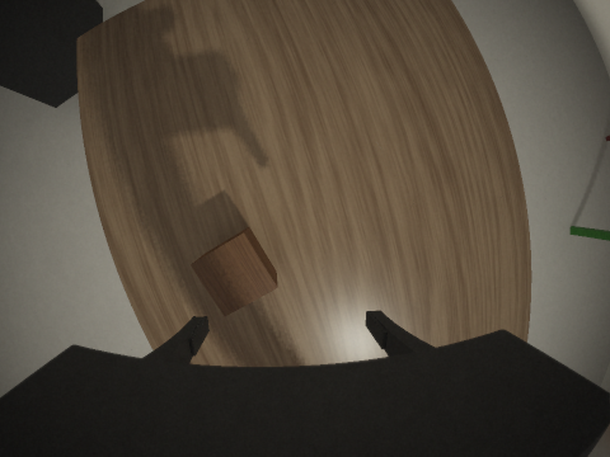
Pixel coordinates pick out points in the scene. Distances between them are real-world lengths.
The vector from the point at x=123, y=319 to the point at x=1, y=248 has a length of 100.9 cm.
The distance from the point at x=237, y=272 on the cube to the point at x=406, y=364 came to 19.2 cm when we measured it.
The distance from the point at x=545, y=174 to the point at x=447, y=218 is 164.9 cm.
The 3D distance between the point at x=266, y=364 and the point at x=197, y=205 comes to 20.8 cm.
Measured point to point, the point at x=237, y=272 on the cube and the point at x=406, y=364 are 19.2 cm apart.
